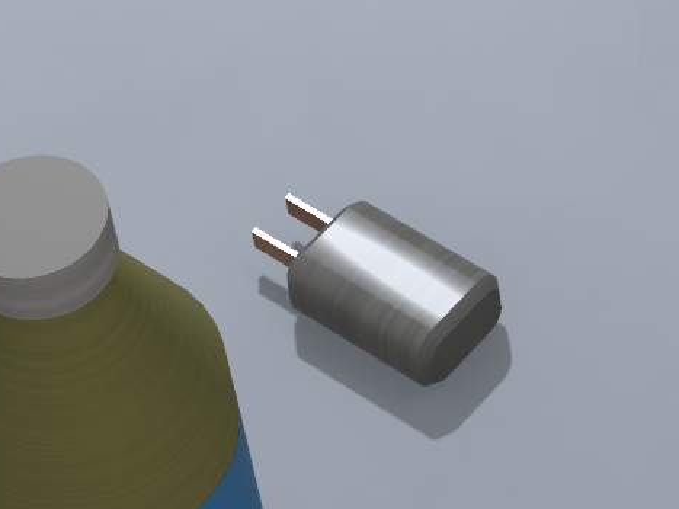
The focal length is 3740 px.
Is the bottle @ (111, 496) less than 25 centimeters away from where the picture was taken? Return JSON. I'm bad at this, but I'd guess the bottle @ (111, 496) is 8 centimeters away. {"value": false}
